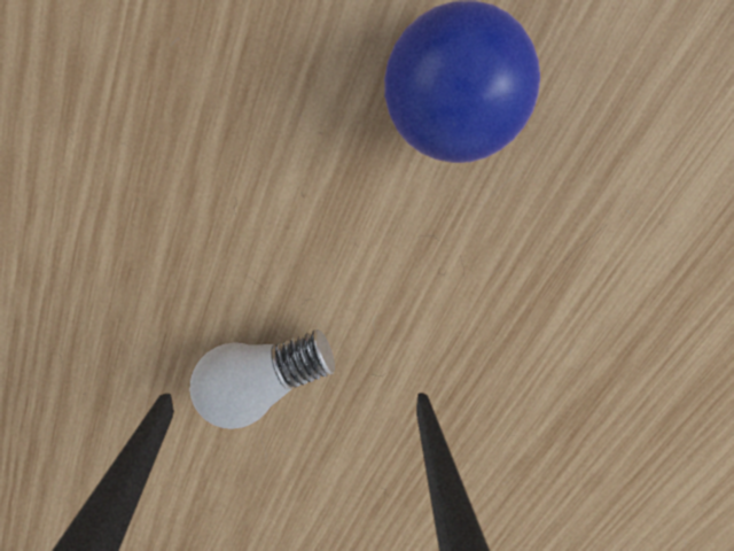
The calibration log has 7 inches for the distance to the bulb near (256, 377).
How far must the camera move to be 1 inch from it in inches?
That would be 6 inches.
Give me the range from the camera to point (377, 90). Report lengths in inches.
6 inches.
